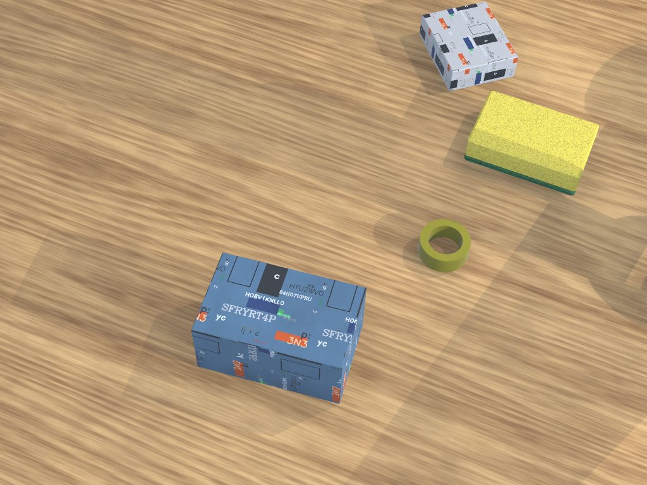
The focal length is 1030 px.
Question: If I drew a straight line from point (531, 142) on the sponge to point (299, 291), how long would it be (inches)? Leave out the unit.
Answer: 11.7

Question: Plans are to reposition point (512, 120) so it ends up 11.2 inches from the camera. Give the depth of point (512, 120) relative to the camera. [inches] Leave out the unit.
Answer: 40

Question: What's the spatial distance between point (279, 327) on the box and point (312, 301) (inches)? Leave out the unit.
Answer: 1.4

